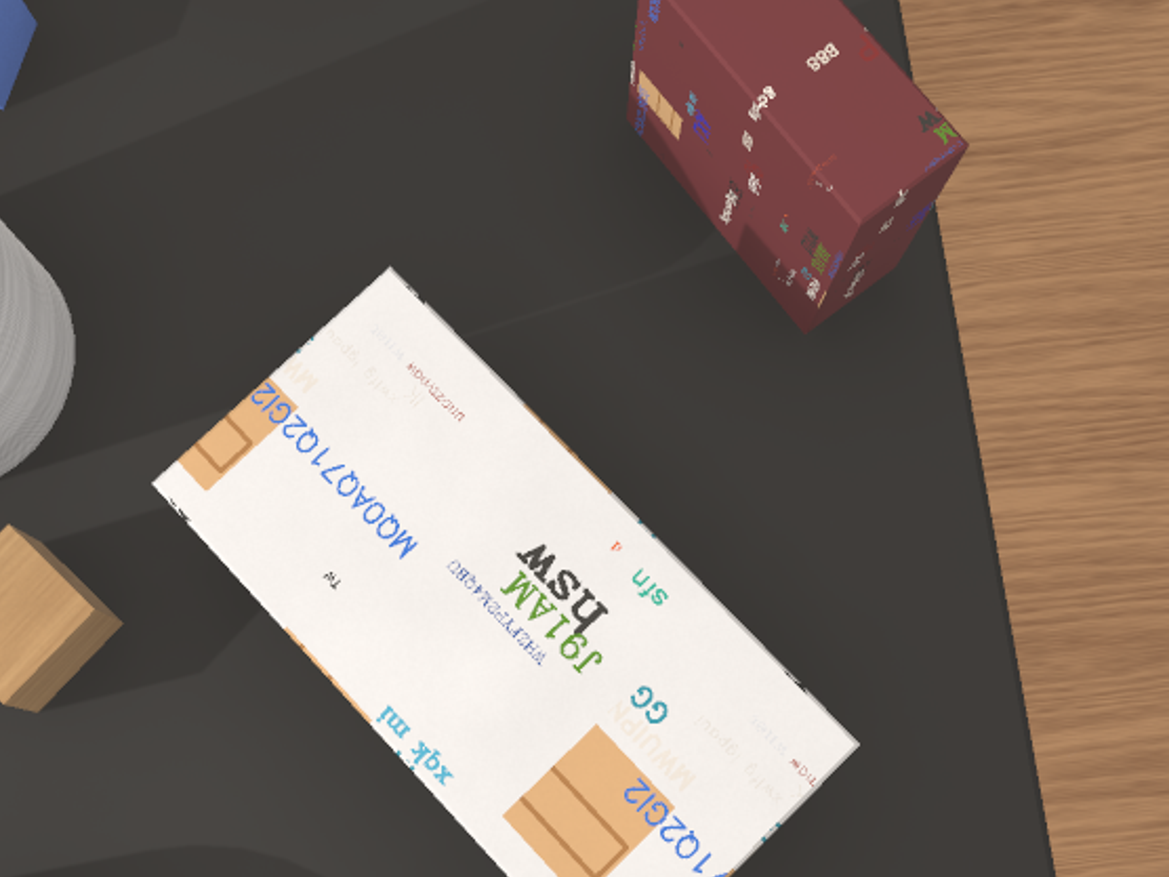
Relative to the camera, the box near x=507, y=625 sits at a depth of 14.5 inches.
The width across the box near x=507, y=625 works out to 2.6 inches.
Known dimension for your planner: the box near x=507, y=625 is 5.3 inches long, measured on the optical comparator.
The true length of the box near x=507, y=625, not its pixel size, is 5.3 inches.
